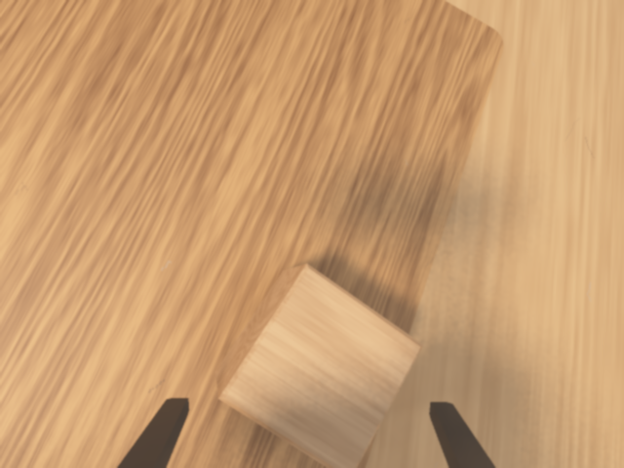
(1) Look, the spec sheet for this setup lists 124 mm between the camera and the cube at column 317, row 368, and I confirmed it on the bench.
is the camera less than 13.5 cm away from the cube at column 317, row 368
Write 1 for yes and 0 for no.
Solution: 1
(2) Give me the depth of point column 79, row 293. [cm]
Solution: 15.3 cm
